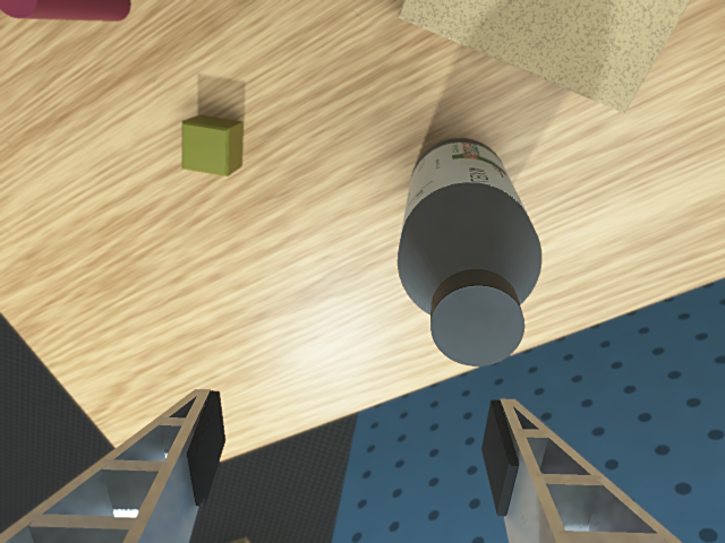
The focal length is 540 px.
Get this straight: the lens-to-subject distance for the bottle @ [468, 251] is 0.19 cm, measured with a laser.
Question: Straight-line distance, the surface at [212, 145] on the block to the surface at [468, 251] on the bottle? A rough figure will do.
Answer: 0.19 m

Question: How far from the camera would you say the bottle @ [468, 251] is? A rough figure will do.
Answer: I think there's been a mix-up: it looks like 0.19 m, not 0.19 cm.

